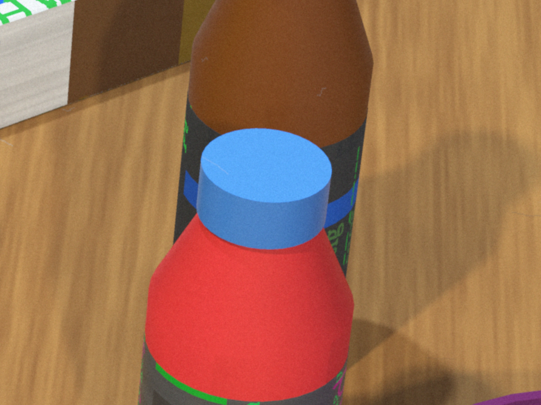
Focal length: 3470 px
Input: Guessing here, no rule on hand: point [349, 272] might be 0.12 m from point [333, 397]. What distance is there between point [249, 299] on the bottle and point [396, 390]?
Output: 0.146 m
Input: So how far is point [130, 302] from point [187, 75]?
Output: 0.118 m
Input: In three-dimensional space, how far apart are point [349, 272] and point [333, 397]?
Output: 0.159 m
